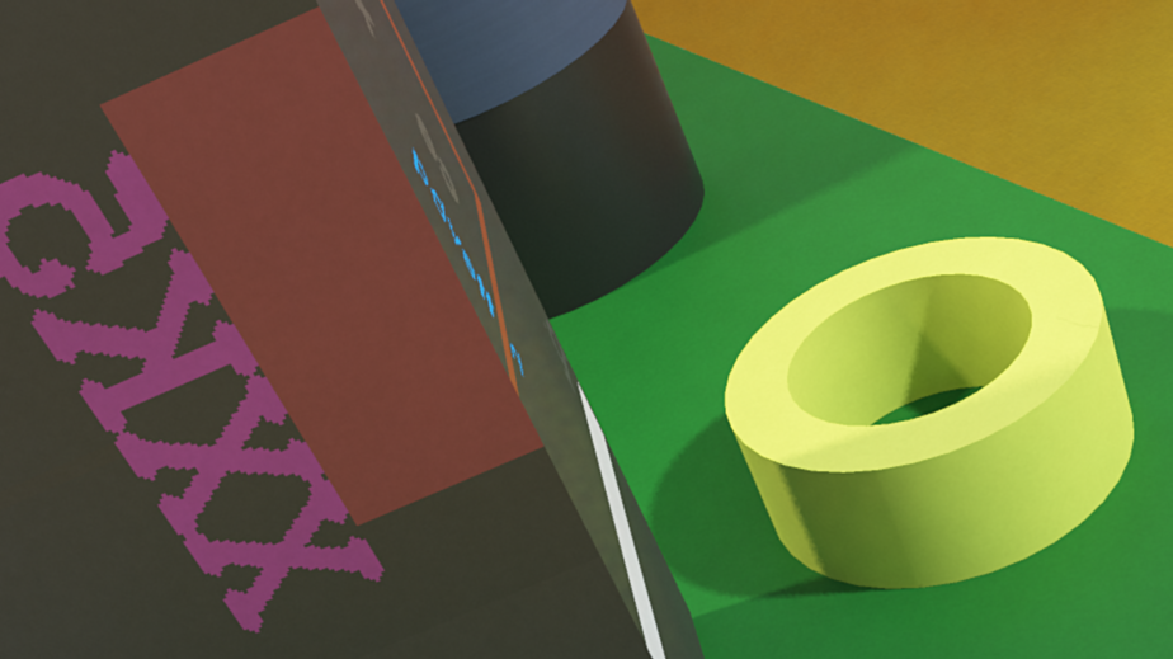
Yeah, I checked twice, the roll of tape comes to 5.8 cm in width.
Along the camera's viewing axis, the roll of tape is 23.8 cm out.
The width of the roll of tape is 5.8 cm.
